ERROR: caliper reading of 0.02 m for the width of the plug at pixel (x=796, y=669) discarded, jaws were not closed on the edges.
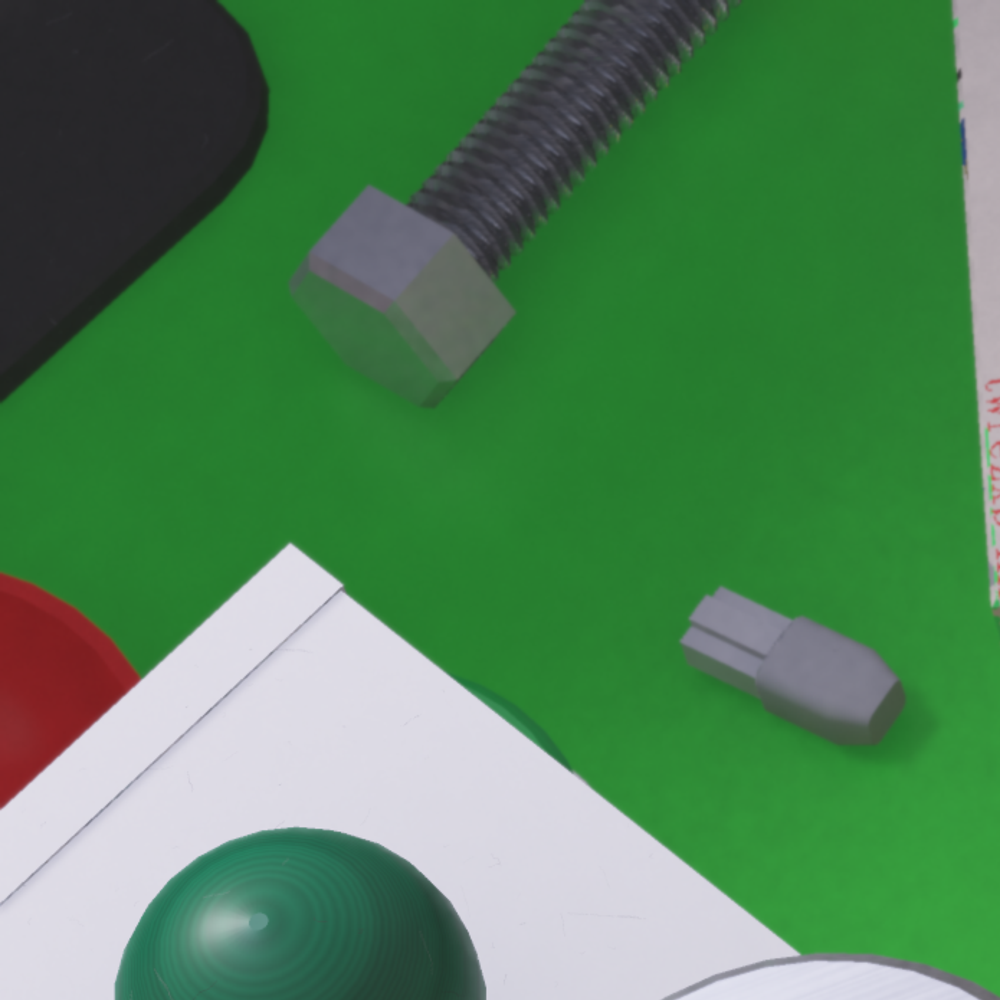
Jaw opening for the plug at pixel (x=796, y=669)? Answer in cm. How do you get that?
Distance ≈ 122.4 cm
Edges: (772, 712), (815, 623)
Size in pixels = √((815 - 772)² + (712 - 623)²) = 99 px
Focal length ≈ 7860 px
True size = distance · size in pixels / focal length = 122.4 · 99 / 7860 = 1.5 cm
